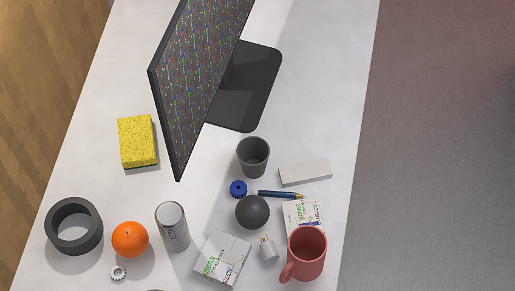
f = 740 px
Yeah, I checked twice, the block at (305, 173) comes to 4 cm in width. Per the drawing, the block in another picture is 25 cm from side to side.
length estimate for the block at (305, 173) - 10 cm.
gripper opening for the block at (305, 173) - 4 cm.
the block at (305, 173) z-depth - 144 cm.
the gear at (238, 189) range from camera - 143 cm.
